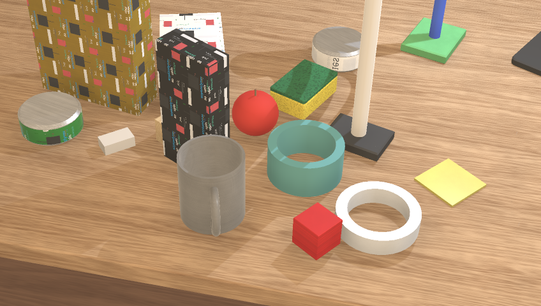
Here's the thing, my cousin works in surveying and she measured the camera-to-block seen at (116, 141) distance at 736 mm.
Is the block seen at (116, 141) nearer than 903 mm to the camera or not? yes
